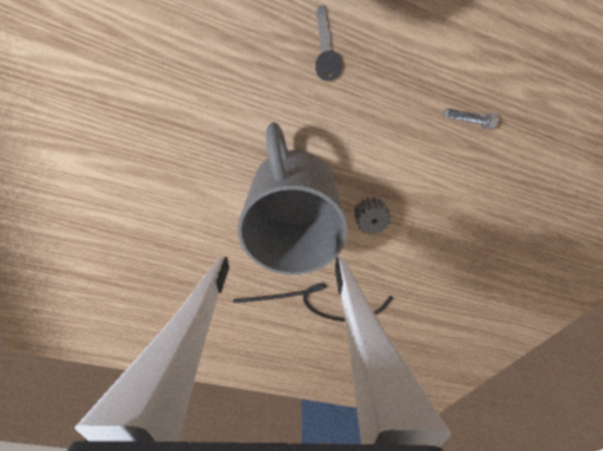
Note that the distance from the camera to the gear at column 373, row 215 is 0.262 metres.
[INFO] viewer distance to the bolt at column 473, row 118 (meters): 0.223
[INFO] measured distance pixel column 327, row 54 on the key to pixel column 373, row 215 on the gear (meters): 0.146
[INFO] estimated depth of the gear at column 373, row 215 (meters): 0.262
